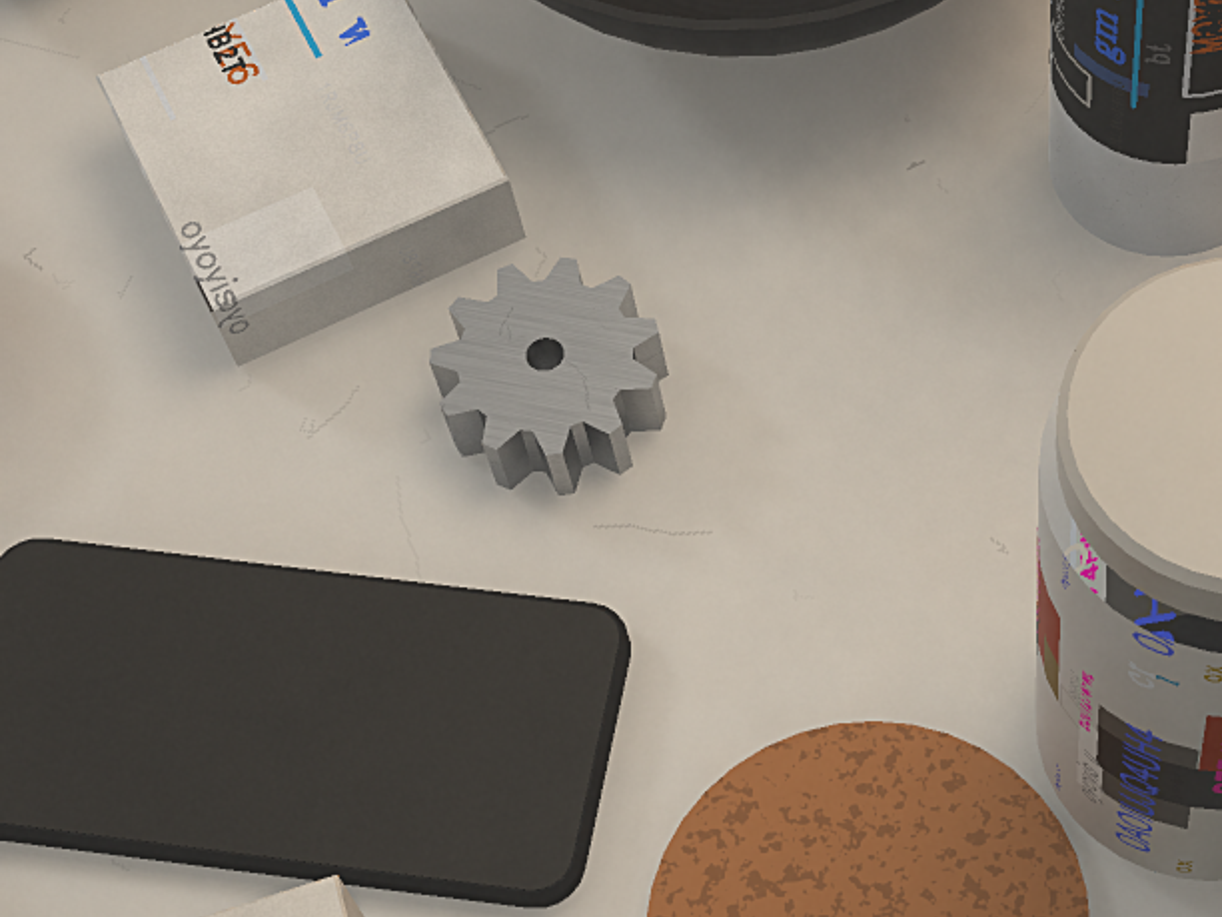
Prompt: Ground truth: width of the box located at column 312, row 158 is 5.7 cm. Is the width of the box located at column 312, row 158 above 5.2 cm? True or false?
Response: True.

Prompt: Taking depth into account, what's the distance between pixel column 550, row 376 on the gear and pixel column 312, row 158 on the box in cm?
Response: Roughly 6.3 cm.

